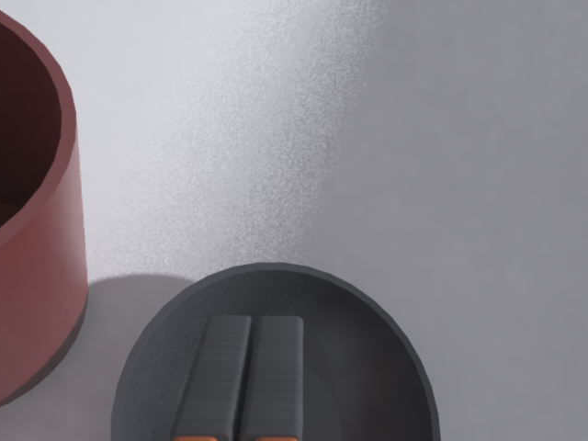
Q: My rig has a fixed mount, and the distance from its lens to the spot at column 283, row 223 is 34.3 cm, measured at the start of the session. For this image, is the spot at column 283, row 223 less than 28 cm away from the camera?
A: no
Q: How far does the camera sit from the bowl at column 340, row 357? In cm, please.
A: 29.4 cm
